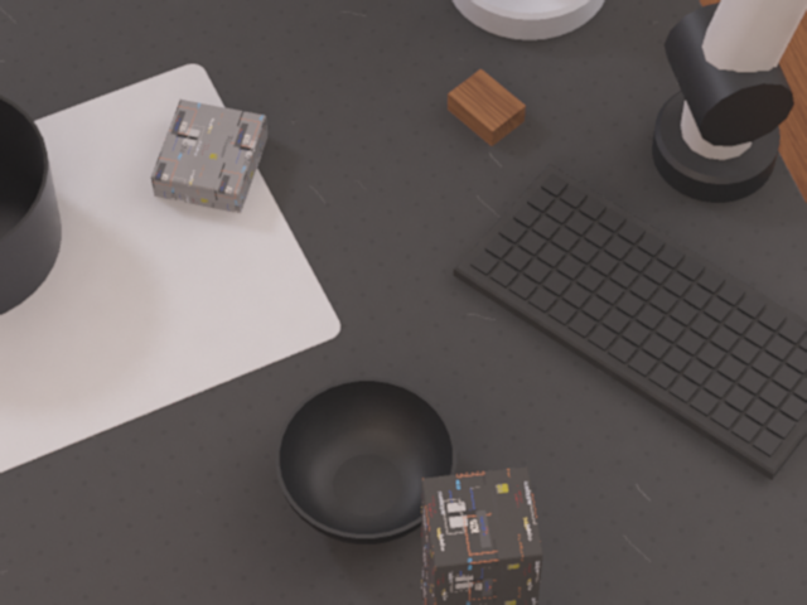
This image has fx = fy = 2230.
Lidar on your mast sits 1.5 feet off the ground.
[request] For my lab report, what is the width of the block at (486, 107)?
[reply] Roughly 0.2 feet
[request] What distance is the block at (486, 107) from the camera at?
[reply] Roughly 6.1 feet
